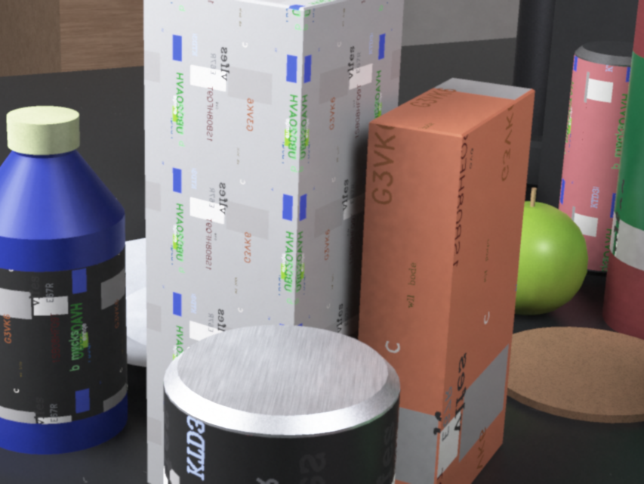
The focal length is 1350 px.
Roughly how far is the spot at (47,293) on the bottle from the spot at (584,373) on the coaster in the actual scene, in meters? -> 0.274 m.
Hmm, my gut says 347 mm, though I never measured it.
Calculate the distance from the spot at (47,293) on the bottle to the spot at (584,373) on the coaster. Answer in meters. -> 0.274 m.
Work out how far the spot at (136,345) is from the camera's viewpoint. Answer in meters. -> 0.676 m.
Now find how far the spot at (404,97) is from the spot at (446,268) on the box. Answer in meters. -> 0.736 m.
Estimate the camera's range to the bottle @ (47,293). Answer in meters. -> 0.562 m.
